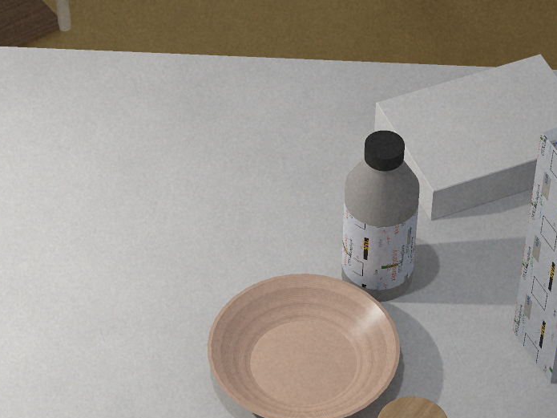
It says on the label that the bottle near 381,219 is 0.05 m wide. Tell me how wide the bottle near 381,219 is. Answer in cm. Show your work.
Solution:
True size = 5.0 cm (given)
There's nothing to calculate: the width is 5.0 cm.
